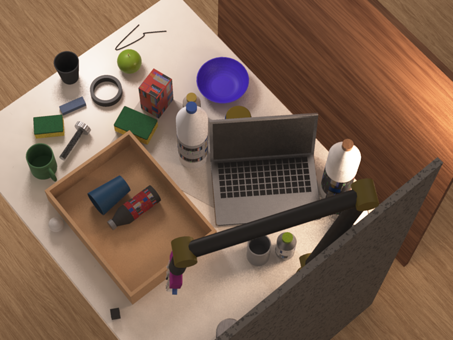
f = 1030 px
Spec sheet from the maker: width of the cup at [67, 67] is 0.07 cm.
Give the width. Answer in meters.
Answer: That 0.07 cm doesn't fit this picture. I'd estimate 0.07 m.
